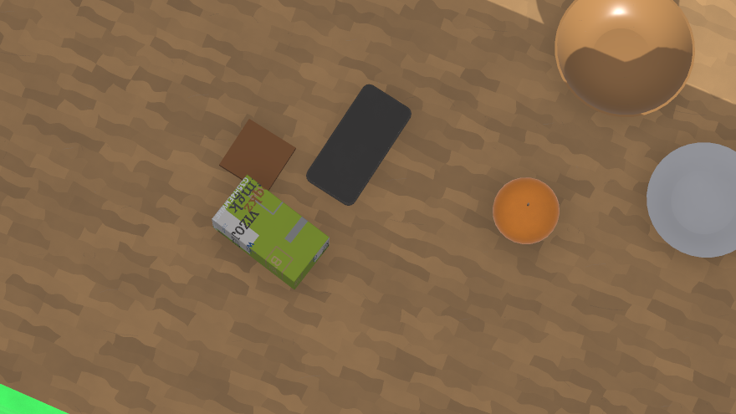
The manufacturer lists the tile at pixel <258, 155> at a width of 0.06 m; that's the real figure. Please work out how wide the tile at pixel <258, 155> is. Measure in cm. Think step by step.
Real size ≈ 6.0 cm (as stated)
So the width is 6.0 cm.
